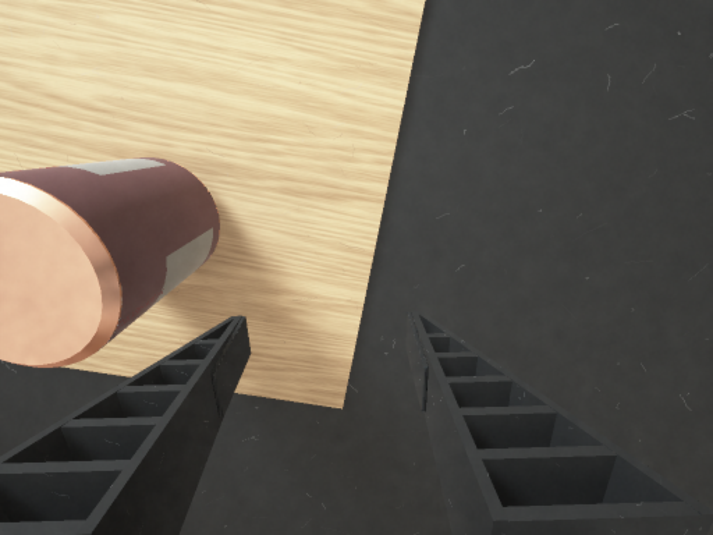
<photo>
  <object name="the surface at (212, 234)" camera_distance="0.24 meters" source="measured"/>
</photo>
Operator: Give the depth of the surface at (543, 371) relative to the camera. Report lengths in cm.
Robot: 29.9 cm
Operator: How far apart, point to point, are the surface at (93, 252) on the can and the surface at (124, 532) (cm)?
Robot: 10.5 cm
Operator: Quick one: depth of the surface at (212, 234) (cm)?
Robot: 24 cm
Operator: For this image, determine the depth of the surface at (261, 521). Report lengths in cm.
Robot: 36.1 cm
